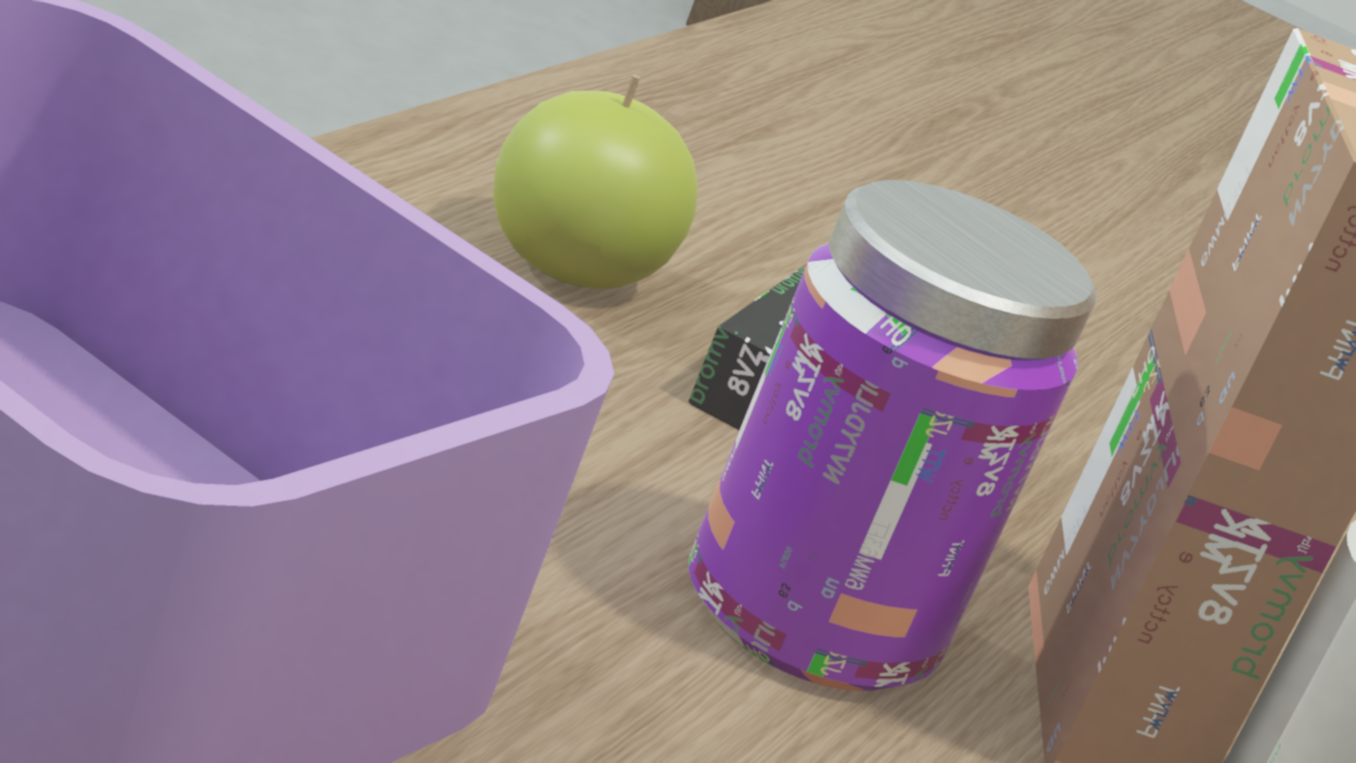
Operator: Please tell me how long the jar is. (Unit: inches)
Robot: 5 inches
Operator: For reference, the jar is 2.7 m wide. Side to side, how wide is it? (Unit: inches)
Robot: Roughly 2.7 inches. The 2.7 m figure must have the wrong number or unit.
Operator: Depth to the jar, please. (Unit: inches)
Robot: 24.3 inches
